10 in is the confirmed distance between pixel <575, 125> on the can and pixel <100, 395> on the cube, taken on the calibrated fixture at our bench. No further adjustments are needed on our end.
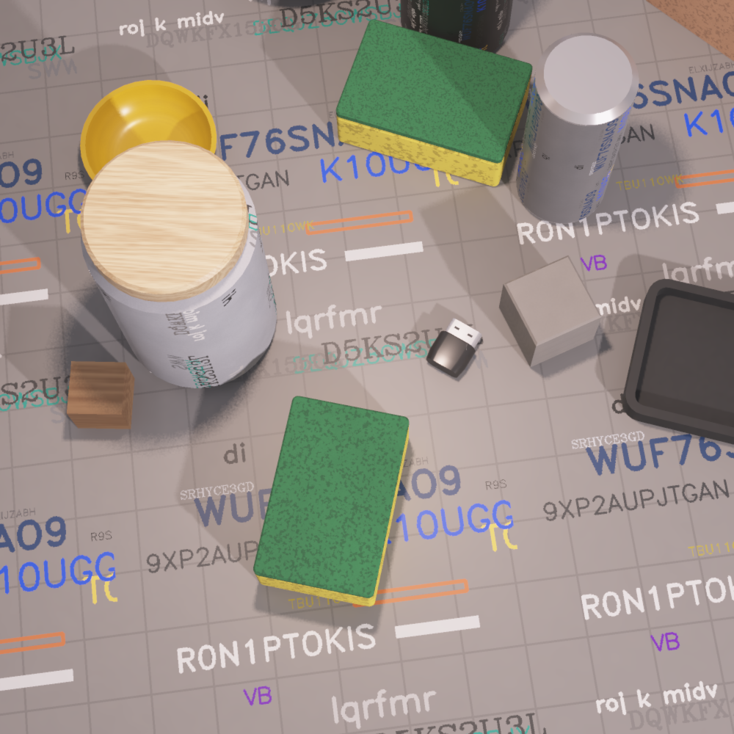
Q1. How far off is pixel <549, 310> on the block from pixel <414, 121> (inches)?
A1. 4.7

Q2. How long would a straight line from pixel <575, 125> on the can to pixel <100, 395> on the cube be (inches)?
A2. 10

